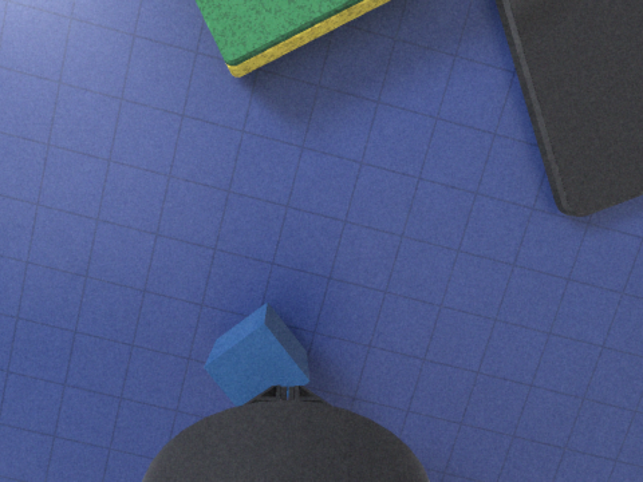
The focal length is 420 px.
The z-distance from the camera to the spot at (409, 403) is 21.9cm.
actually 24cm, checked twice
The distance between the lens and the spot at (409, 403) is 24cm.
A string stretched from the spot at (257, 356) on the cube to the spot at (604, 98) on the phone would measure 21cm.
